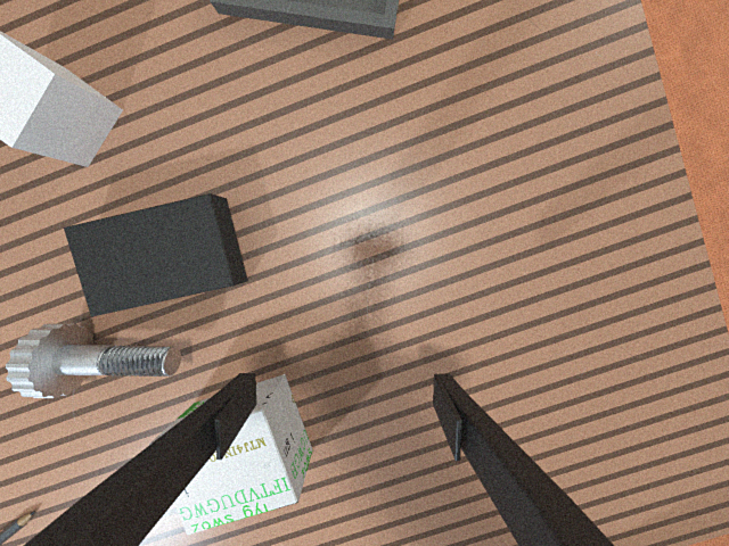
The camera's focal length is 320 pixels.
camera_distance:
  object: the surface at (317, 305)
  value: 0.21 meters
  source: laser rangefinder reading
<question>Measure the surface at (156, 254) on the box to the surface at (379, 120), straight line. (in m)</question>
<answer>~0.157 m.</answer>
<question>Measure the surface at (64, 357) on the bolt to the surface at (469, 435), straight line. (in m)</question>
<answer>~0.226 m.</answer>
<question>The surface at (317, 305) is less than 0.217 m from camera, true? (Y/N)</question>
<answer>Y.</answer>
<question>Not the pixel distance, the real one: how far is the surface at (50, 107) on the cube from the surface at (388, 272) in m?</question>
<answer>~0.203 m.</answer>
